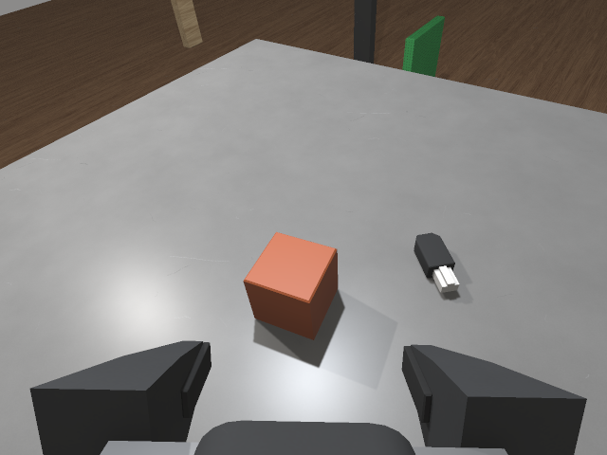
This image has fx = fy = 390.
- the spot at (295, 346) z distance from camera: 24.2cm.
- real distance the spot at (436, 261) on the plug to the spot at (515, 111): 24.9cm.
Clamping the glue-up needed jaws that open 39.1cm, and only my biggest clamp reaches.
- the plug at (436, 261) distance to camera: 26.4cm.
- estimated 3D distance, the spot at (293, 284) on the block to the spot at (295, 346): 4.6cm.
